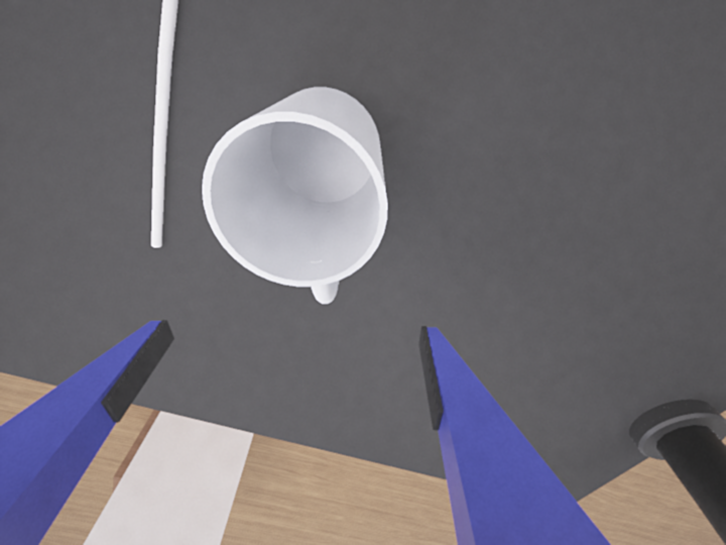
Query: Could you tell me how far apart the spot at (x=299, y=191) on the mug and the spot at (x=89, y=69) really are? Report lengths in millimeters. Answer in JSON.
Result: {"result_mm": 146}
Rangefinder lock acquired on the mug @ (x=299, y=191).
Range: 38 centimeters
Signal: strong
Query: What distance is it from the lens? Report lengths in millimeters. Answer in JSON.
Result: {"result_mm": 380}
